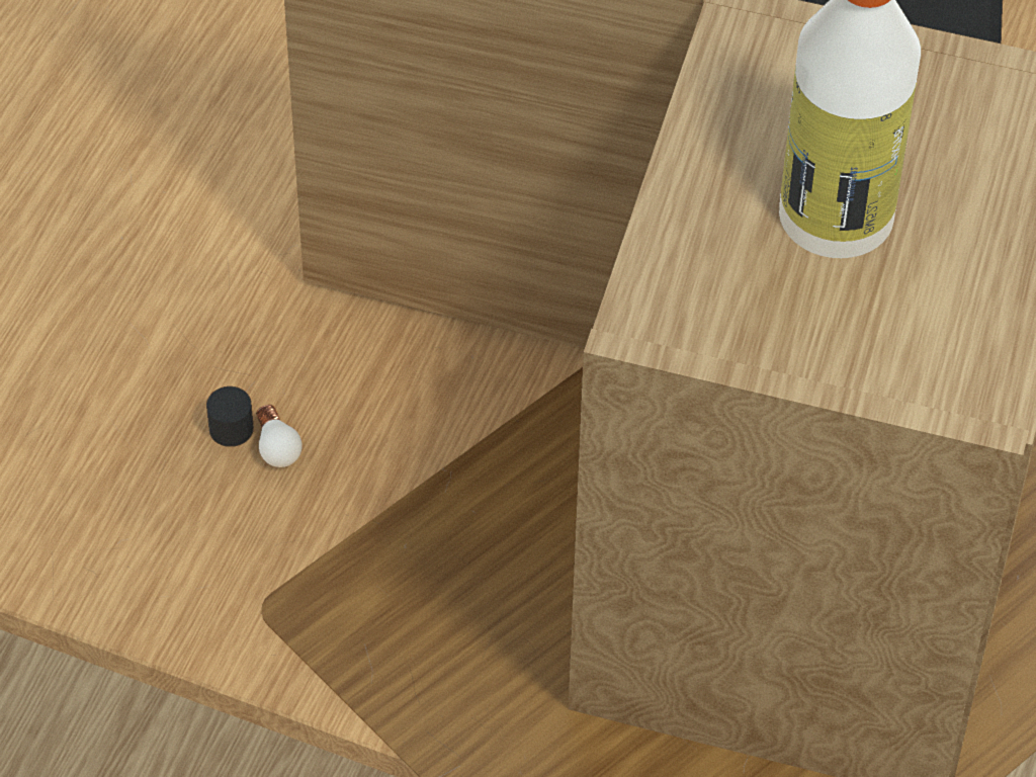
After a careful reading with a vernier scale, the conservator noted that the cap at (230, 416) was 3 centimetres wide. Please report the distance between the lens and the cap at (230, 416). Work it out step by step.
Actual size ~ 3.0 cm, as given
Opposite edges: (207, 418), (252, 414)
Apparent size = sqrt((252 - 207)**2 + (418 - 414)**2) = 45 px
Focal length ~ 3360 px
Depth = focal length * actual size / apparent size = 3360 * 3.0 / 45 = 224.0 cm
